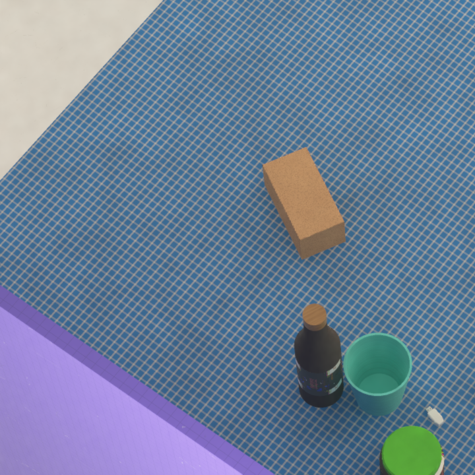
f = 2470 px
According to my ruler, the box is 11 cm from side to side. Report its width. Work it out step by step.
Real size ≈ 11.0 cm (from the question)
Answer: 11.0 cm
